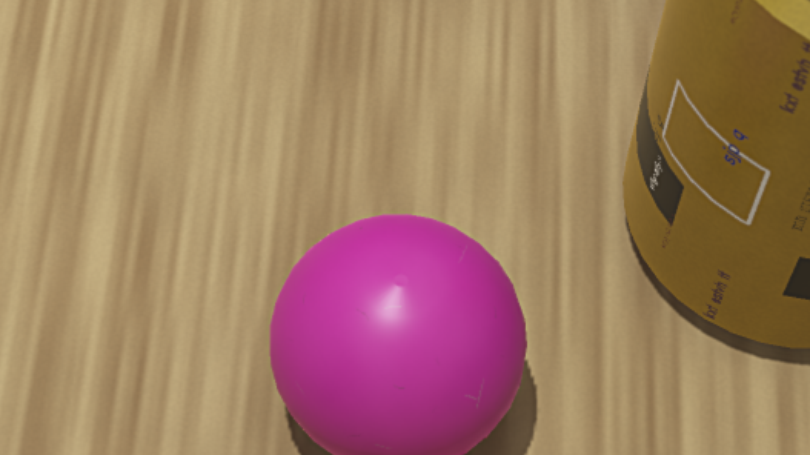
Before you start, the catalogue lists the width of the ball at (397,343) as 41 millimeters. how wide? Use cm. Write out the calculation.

Real size = 4.1 cm (given)
There's nothing to calculate: the width is 4.1 cm.
